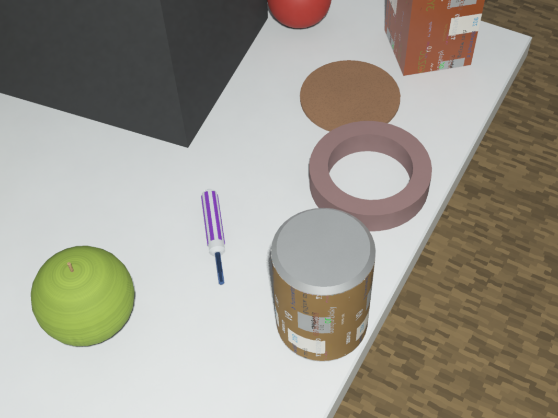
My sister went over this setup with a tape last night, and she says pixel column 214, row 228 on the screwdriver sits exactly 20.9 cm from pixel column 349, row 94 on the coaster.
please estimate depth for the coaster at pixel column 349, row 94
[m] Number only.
0.801
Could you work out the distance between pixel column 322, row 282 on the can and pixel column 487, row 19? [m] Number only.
1.846
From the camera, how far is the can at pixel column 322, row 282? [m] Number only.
0.549
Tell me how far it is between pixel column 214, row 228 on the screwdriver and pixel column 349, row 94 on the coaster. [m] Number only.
0.209
